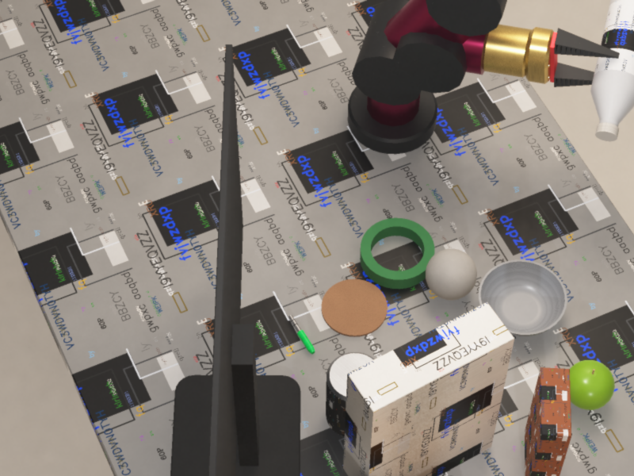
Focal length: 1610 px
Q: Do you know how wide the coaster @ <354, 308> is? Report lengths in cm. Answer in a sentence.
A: That'd be about 9 centimetres.
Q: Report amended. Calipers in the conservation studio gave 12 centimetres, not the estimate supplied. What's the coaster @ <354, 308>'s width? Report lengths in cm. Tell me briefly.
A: 12 centimetres
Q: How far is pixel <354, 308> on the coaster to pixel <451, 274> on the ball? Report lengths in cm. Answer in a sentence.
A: It comes to 19 centimetres.
